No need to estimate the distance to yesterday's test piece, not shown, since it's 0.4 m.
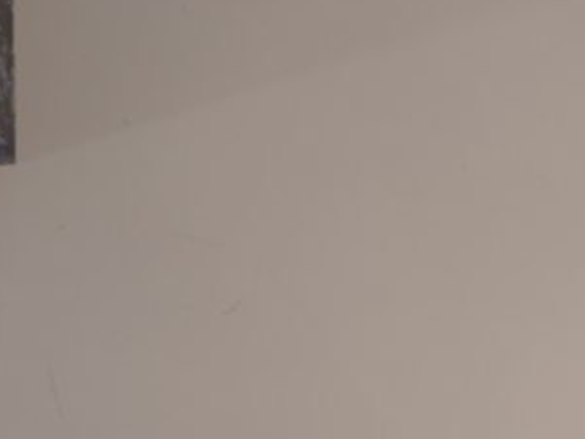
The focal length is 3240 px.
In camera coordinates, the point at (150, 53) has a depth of 1.3 m.
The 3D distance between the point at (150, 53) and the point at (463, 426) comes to 0.2 m.
